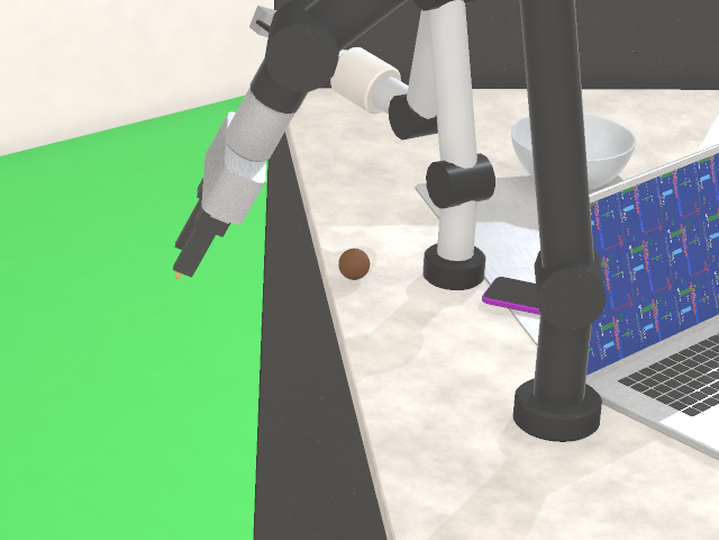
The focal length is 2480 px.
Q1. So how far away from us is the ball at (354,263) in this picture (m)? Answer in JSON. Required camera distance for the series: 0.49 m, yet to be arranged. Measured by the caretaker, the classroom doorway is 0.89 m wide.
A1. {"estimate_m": 3.11}

